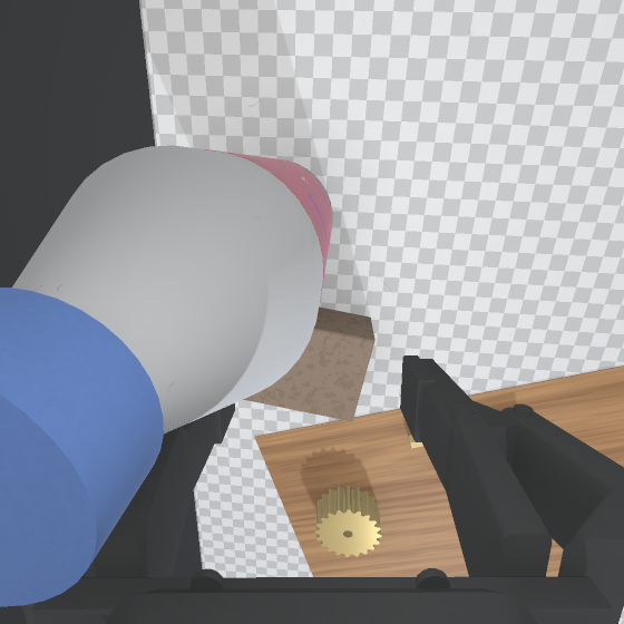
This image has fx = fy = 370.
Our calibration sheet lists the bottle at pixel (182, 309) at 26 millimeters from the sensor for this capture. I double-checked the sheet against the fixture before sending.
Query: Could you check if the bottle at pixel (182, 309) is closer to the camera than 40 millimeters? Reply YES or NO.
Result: YES.
